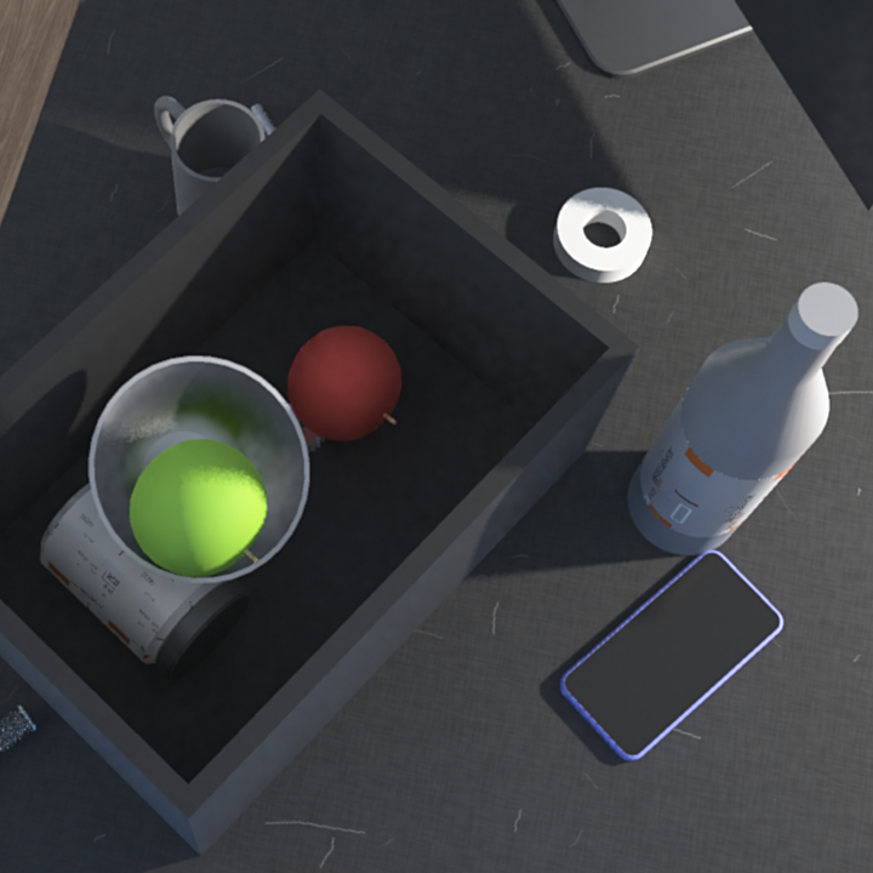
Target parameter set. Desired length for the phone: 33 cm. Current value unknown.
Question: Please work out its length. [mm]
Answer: The overall length of the phone works out to 145mm.

